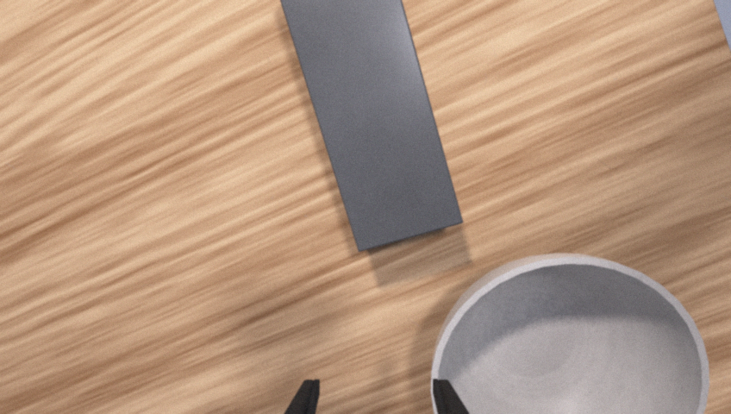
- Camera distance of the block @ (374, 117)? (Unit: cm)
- 19.4 cm.
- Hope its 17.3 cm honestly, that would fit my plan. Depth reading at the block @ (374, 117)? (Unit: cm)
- 19.4 cm.
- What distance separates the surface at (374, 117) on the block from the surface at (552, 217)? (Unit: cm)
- 11.3 cm.
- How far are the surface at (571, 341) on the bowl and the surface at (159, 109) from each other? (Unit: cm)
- 26.1 cm.
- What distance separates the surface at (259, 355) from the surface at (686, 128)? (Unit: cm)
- 26.3 cm.
